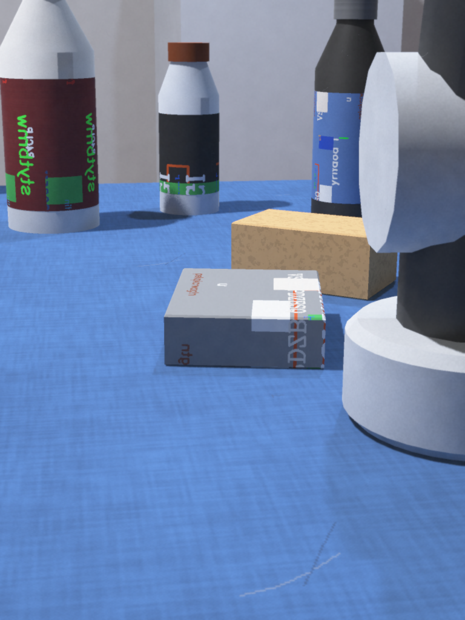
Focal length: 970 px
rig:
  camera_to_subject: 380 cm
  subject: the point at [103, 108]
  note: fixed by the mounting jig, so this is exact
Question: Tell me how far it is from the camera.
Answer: It's 380 cm.

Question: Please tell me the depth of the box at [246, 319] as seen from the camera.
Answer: That's 46 cm.

